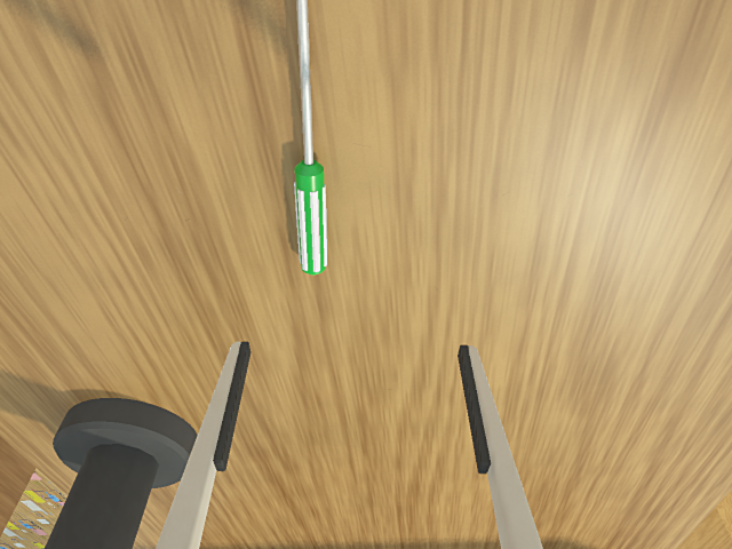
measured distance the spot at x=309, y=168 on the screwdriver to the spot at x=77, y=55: 3 inches.
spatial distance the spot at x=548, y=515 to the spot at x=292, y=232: 14 inches.
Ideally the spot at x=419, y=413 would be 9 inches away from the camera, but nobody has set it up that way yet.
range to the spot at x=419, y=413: 13 inches.
